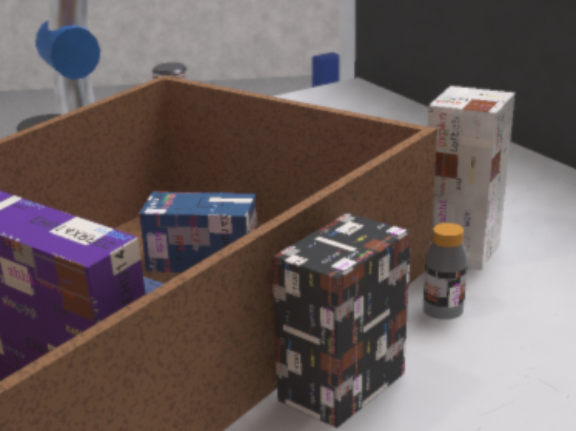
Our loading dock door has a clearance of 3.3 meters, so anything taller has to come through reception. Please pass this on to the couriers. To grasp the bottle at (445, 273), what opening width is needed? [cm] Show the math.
Depth ≈ 98.4 cm
Endpoints: (426, 270), (466, 272)
Size in pixels = √((466 - 426)² + (272 - 270)²) = 40 px
Focal length ≈ 950 px
Actual size = depth · size in pixels / focal length = 98.4 · 40 / 950 = 4.1 cm
